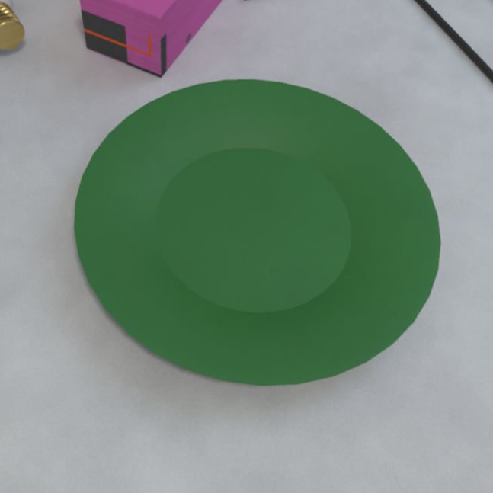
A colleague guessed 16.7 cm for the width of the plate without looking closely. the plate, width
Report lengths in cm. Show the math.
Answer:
Distance from the camera ≈ 24.6 cm
Opposite edges: (75, 209), (438, 254)
Size in the image = √((438 − 75)² + (254 − 209)²) = 366 px
Focal length ≈ 640 px
Real size = distance from the camera × size in the image / focal length = 24.6 × 366 / 640 = 14.1 cm
